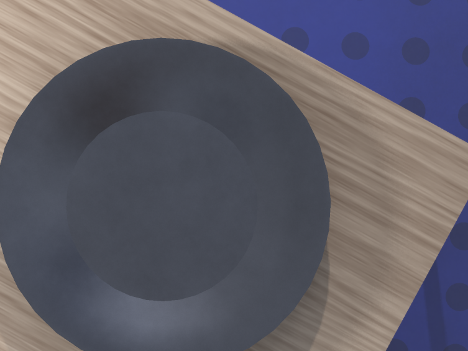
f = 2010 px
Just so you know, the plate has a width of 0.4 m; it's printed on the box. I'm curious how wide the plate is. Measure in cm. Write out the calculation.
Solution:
Actual span = 40.0 cm (your figure)
So the width is 40.0 cm.
